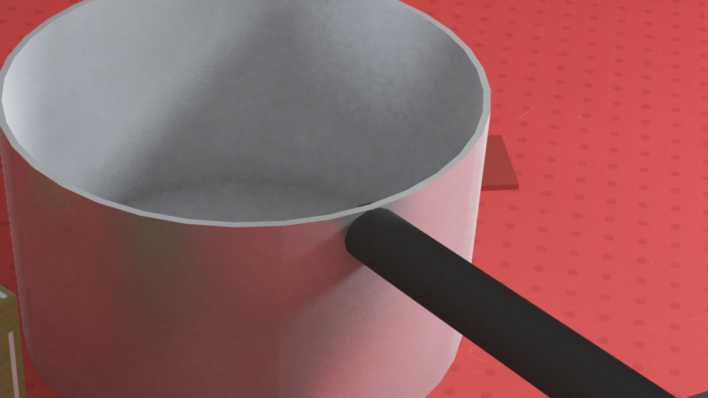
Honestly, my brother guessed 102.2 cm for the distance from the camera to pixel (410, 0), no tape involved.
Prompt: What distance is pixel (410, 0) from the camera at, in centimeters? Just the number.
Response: 100.9

